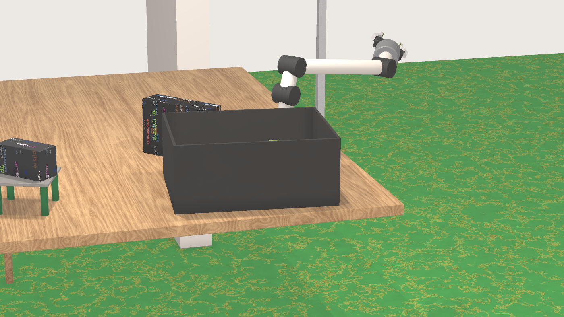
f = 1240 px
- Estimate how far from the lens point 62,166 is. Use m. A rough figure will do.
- That's 3.3 meters.
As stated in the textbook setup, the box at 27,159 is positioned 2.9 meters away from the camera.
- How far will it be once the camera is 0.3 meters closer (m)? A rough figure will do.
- Going by the figure you gave, it's 2.6 meters.
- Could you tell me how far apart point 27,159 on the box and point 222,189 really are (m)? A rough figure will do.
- 0.5 meters
